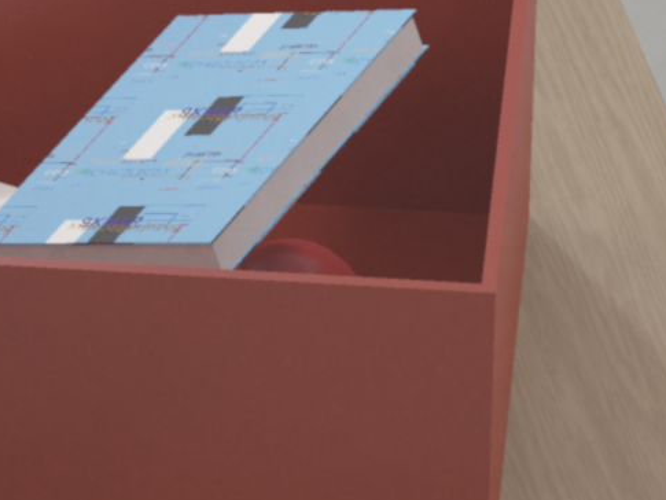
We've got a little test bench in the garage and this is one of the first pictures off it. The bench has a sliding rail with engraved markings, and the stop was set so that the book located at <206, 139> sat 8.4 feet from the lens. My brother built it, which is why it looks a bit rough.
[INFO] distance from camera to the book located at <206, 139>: 8.4 feet
